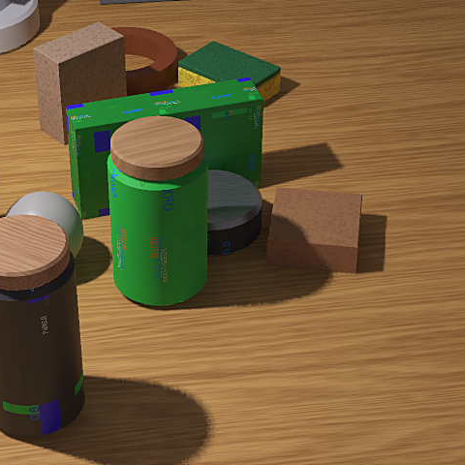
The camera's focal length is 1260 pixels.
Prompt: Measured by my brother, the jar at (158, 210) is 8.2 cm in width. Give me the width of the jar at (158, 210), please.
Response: 8.2 cm.

